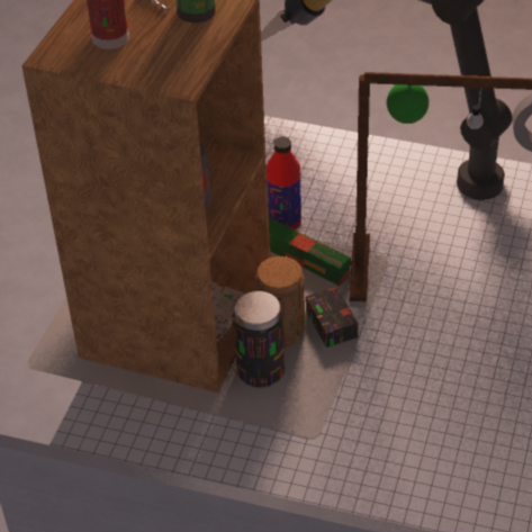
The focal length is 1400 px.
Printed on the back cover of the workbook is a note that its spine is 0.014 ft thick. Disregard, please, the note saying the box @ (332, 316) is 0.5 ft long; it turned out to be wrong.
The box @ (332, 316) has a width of 0.2 ft.
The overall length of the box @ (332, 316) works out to 0.3 ft.
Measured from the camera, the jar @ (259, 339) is 7.1 ft away.
